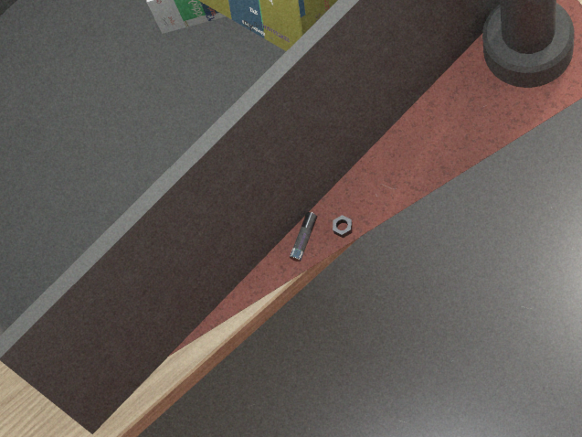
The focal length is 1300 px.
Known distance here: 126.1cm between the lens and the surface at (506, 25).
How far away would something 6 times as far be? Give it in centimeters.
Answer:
It works out to 756.6cm.
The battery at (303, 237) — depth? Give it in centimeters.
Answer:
It's 128.3cm away.
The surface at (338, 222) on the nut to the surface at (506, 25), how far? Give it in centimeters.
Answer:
Straight line: 25.1cm.
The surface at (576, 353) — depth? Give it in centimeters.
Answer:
Depth: 224.9cm.
